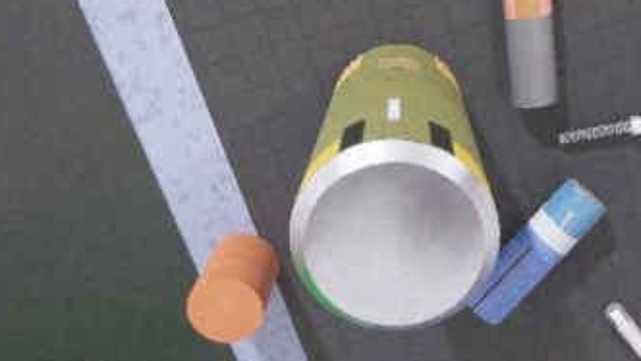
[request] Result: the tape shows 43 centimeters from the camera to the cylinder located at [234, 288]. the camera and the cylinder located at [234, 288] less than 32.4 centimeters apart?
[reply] nope
